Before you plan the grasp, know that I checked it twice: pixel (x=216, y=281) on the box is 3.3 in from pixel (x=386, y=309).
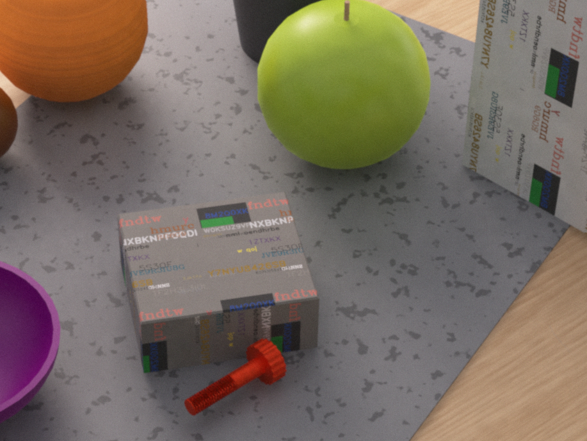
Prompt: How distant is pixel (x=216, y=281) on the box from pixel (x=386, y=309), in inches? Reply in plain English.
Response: Going straight from pixel (x=216, y=281) on the box to pixel (x=386, y=309) covers 3.3 in.

